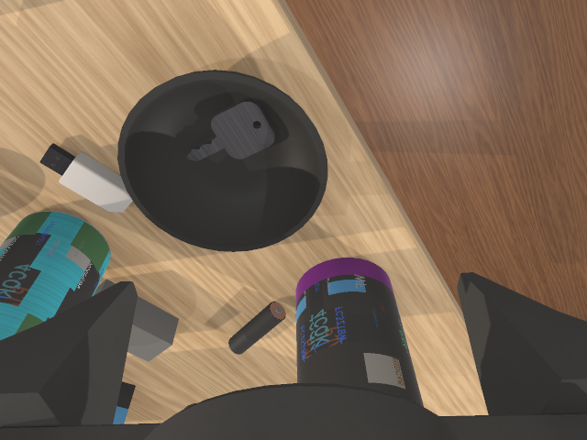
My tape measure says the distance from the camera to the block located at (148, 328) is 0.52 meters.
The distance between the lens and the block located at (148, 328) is 0.52 meters.
